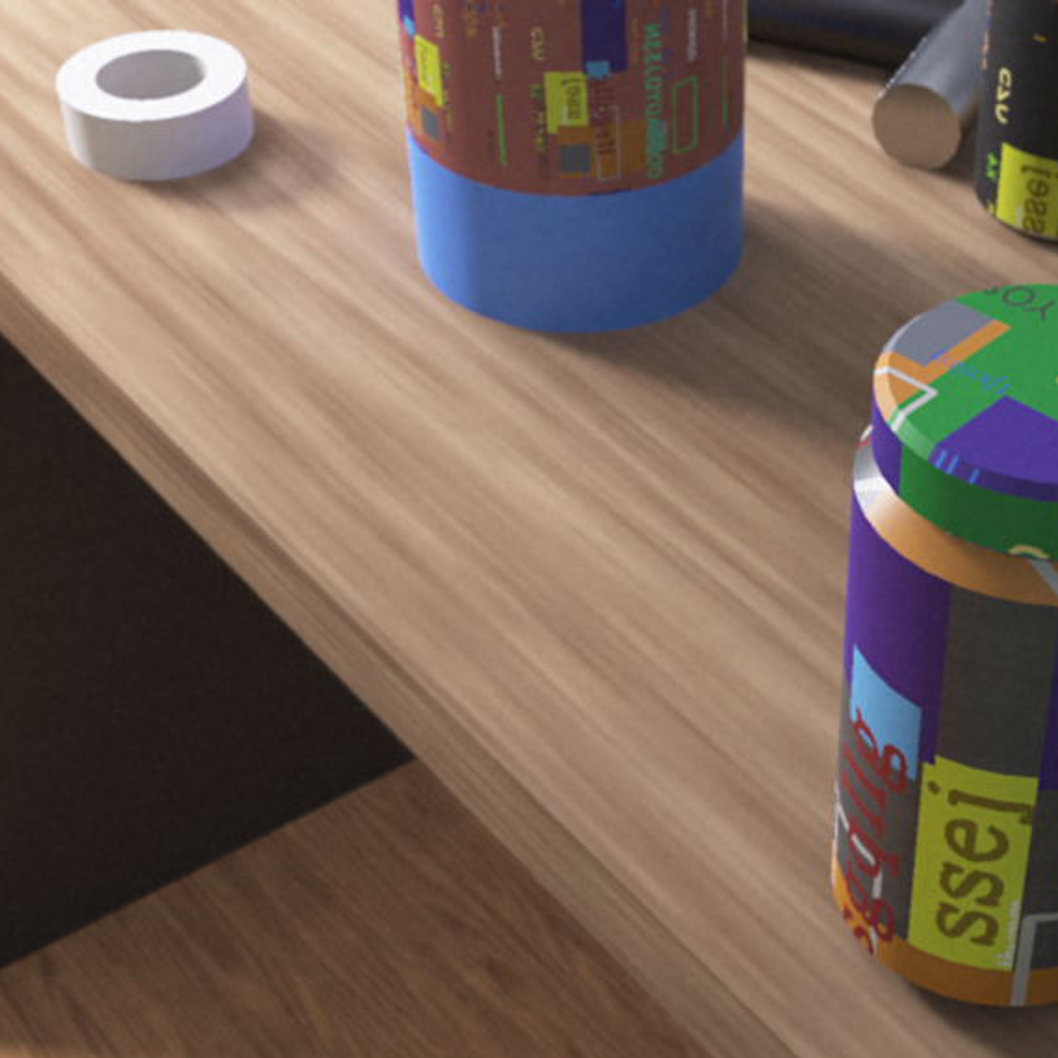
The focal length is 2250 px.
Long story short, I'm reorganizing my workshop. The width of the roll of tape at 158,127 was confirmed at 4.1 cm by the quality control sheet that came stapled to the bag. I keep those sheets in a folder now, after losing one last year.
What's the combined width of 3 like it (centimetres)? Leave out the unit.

12.3

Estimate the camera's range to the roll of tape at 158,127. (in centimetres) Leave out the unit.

50.8

